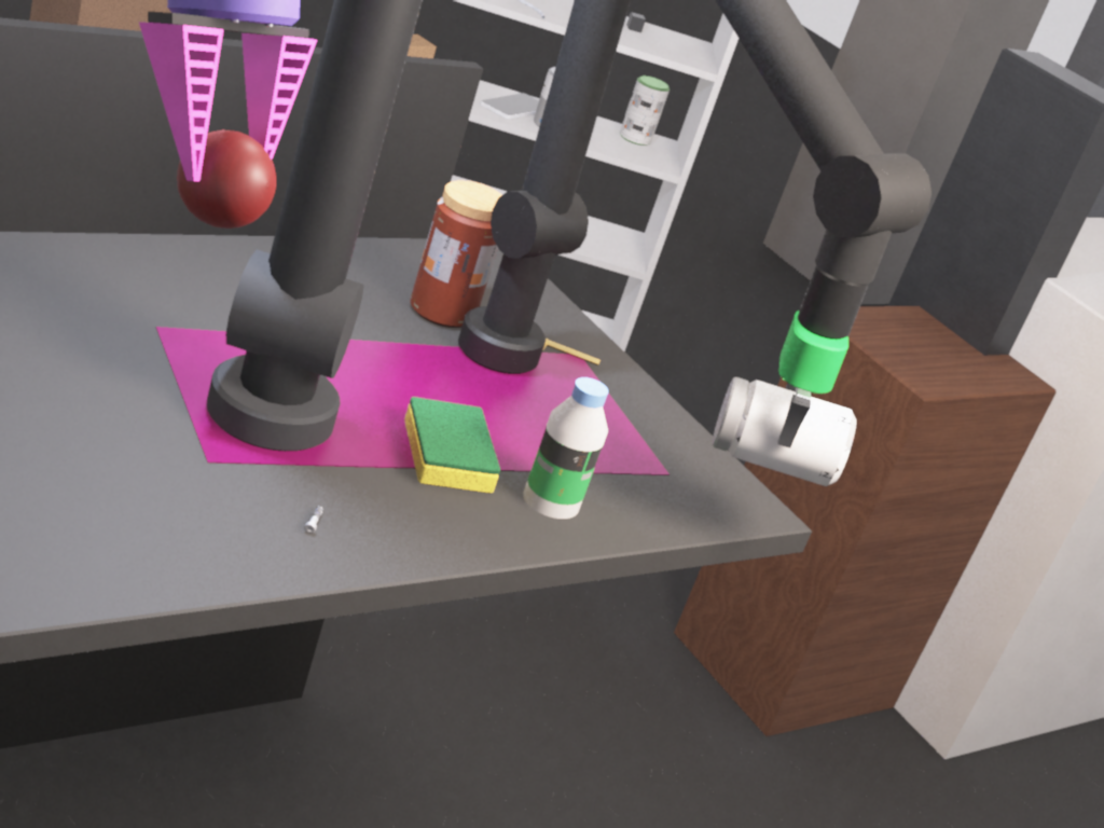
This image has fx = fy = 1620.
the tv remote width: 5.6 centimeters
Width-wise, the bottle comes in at 5 centimeters.
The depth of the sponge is 147 centimeters.
